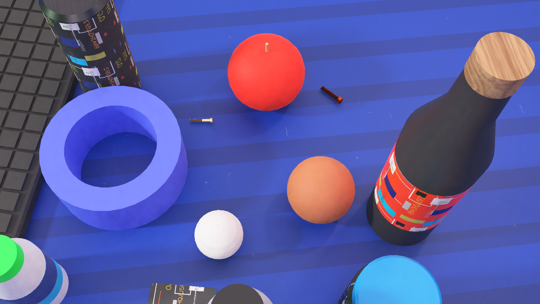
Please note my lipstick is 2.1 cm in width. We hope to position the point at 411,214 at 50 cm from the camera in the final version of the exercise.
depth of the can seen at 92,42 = 43.4 cm.
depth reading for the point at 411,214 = 40.8 cm.
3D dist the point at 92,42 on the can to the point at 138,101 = 6.5 cm.
